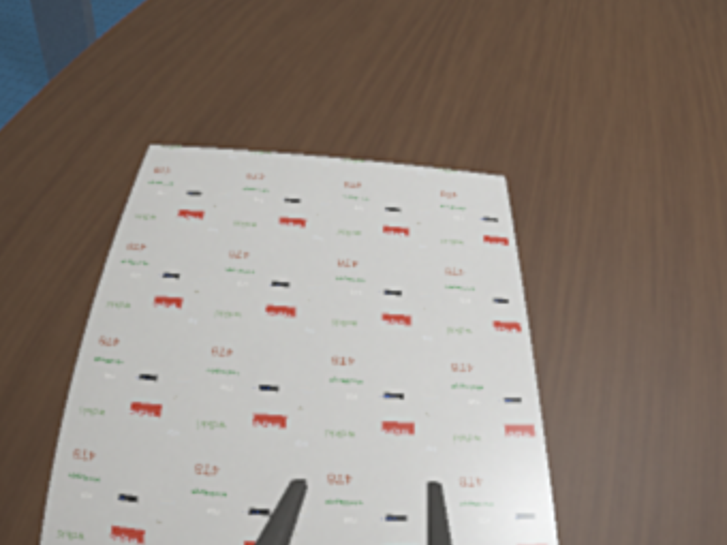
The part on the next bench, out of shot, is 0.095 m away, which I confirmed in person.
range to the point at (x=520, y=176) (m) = 0.342
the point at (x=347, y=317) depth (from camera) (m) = 0.272
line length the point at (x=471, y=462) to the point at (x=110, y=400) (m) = 0.156
